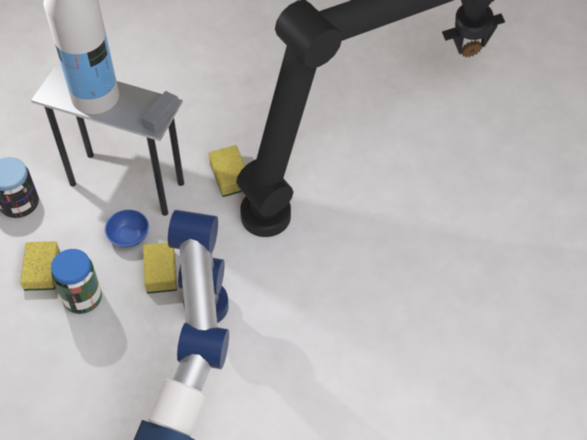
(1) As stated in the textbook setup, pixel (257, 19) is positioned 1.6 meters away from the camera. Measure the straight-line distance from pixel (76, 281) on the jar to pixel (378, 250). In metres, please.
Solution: around 0.42 meters
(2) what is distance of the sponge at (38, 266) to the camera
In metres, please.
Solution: around 1.3 meters
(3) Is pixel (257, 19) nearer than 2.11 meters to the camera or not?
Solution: yes
